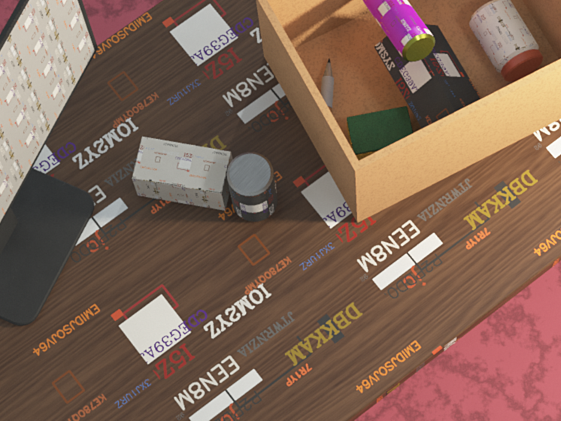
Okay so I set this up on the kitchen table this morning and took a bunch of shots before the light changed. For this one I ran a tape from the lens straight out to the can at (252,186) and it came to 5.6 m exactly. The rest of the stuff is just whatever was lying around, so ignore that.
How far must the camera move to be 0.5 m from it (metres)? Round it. 5.1 m
